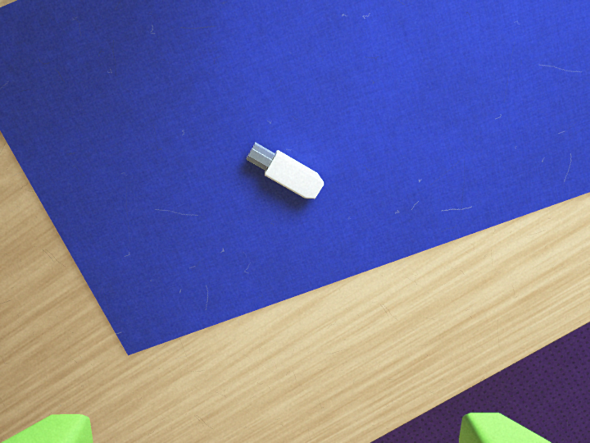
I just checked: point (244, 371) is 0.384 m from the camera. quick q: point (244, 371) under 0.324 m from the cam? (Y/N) N.
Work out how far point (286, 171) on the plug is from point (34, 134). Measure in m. The segment joining point (286, 171) on the plug and point (34, 134) has a length of 0.162 m.
